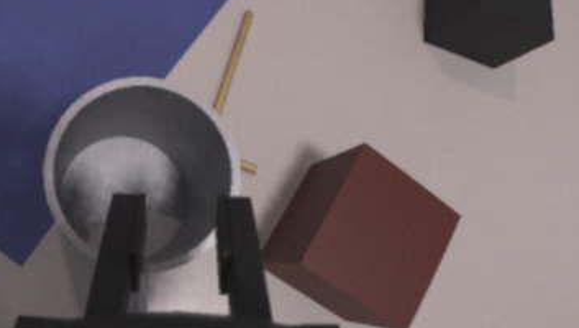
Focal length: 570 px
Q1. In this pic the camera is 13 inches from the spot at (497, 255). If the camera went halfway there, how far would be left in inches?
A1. 6.5 inches.

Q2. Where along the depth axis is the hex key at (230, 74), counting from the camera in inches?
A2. 11.1 inches.

